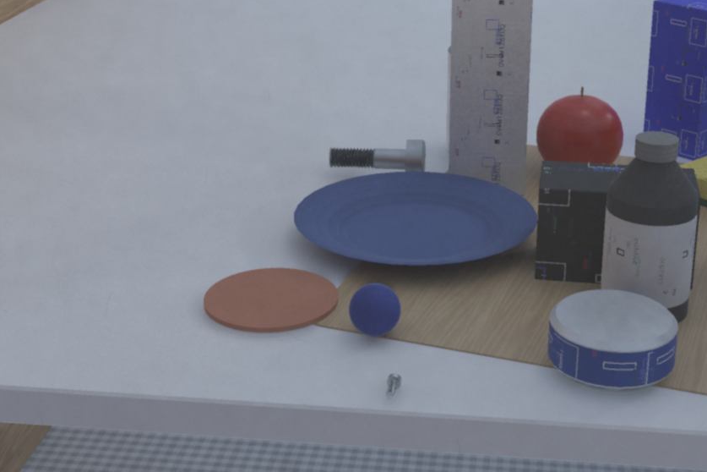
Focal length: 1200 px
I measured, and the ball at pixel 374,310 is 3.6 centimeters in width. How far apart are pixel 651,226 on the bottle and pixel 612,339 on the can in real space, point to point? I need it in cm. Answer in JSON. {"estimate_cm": 10.2}
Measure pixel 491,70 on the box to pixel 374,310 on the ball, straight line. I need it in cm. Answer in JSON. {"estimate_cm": 31.7}
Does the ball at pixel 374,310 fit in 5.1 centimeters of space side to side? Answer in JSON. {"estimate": true}
